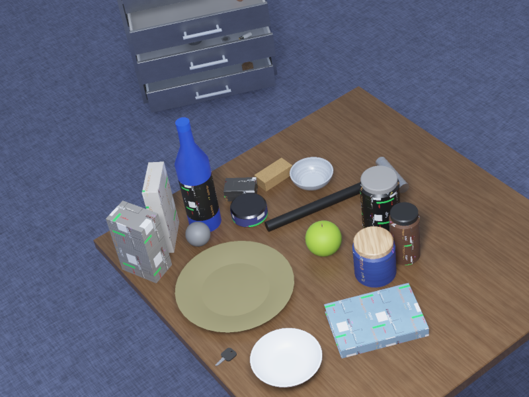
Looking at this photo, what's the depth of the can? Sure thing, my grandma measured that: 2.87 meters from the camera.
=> 2.87 meters.
